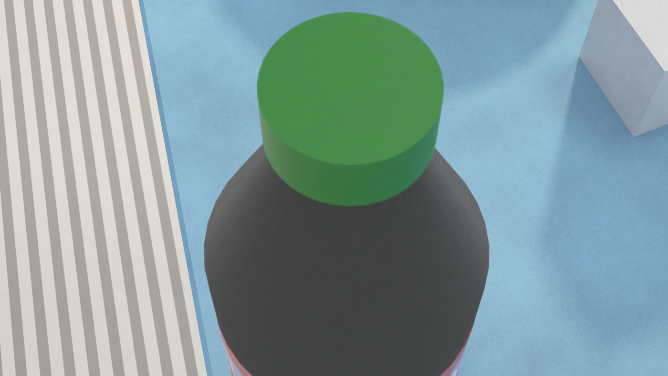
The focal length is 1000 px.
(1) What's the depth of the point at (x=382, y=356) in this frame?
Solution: It's about 19cm away.
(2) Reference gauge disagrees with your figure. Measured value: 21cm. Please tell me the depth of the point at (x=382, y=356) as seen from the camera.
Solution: 21cm from the camera.
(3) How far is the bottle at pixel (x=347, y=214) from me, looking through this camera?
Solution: That's 19cm.
